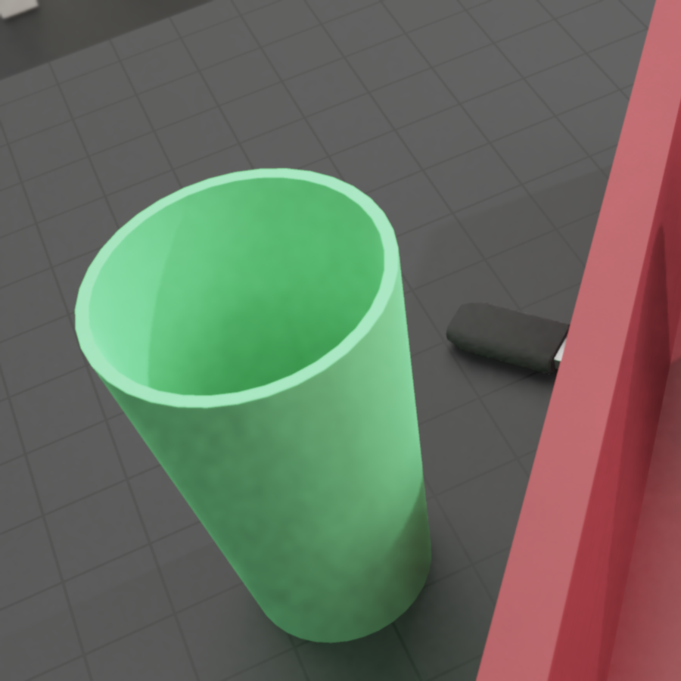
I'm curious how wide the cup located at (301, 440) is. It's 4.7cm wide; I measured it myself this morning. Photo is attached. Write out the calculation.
True size = 4.7 cm (your figure)
There's nothing to calculate: the width is 4.7 cm.
